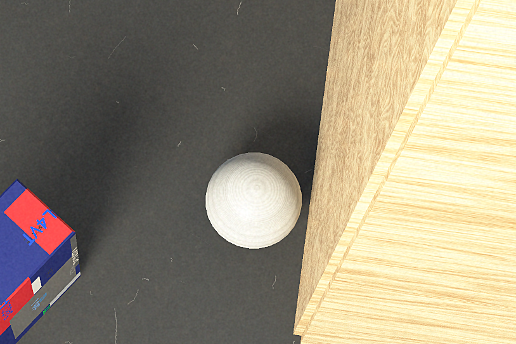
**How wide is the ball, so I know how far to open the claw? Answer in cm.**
3.9 cm

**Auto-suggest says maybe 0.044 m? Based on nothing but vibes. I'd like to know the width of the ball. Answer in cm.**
3.9 cm

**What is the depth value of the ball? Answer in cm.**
75 cm

